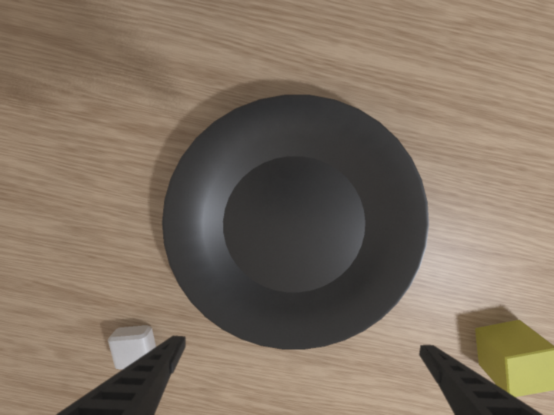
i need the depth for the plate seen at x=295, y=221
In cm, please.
28.8 centimetres

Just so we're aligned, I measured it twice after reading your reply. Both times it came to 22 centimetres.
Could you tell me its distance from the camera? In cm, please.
22 centimetres

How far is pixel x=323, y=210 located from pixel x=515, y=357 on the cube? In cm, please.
16.4 centimetres

